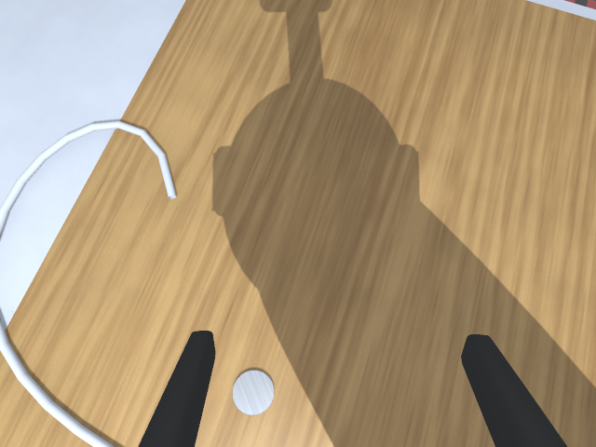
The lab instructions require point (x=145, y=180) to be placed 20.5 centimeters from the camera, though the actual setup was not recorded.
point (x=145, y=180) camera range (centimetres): 24.1
